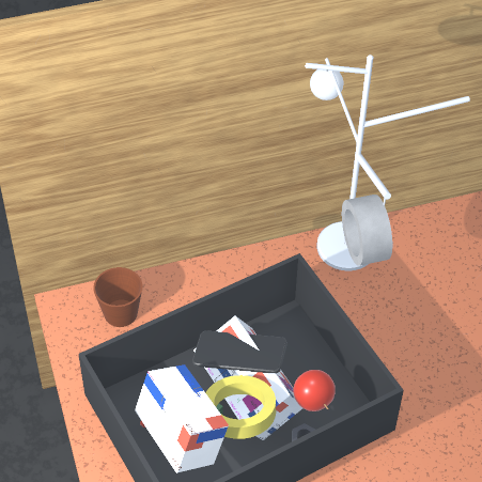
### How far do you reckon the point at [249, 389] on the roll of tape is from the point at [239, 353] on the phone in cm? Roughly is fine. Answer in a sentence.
I get 7 cm.

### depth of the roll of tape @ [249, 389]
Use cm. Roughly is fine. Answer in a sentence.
I'd estimate 193 cm.

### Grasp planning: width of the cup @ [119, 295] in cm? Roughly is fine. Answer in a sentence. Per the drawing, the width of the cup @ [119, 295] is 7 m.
7 m can't be right. It looks like about 7 cm.

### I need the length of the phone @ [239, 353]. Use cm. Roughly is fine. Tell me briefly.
around 14 cm

